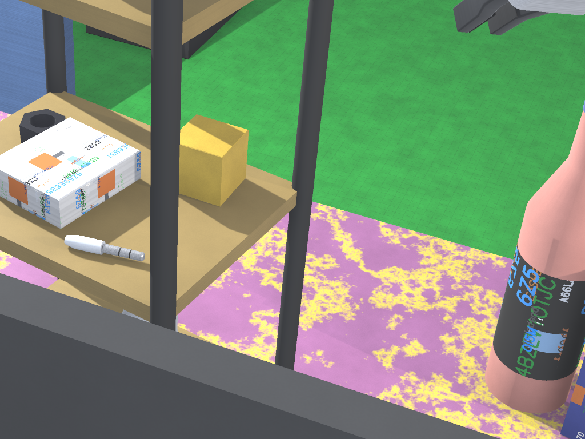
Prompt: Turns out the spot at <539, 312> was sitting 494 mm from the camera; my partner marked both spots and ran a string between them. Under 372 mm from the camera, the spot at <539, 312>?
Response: no

